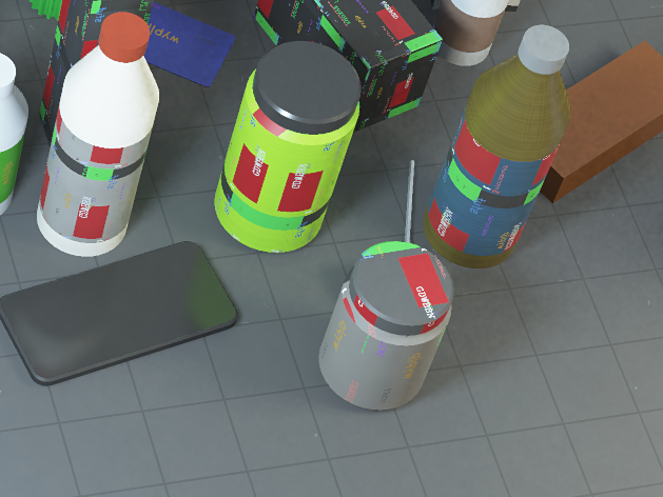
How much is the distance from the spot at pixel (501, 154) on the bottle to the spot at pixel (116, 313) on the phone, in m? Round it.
~0.3 m.

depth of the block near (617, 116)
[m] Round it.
~2 m.

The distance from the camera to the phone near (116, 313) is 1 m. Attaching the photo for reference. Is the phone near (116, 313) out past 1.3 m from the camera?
No.

